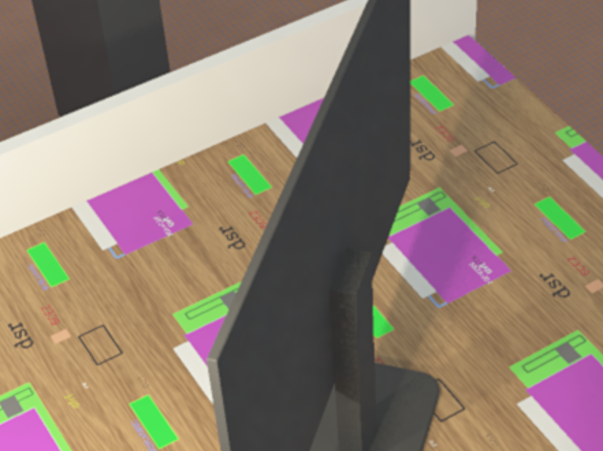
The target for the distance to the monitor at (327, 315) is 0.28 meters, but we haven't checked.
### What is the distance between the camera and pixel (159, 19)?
2.5 meters

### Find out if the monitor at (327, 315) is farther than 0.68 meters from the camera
yes

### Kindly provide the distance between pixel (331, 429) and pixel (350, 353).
0.19 meters

